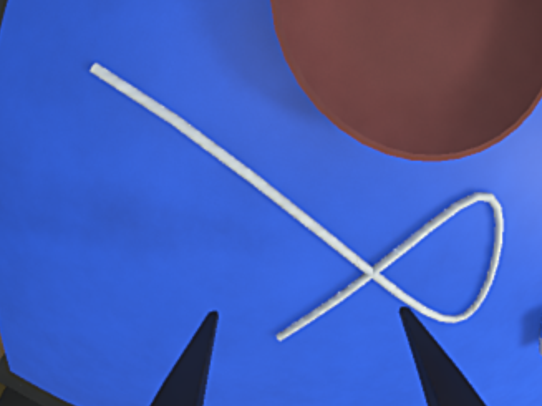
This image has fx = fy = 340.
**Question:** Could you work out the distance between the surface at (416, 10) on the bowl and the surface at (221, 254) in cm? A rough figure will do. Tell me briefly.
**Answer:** Looks like 15 cm.

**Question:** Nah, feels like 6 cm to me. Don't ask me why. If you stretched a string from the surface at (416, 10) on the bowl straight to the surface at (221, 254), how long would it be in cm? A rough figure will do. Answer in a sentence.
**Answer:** The distance is about 15 cm.

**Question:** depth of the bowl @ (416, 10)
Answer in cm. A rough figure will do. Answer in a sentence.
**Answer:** The depth is 12 cm.

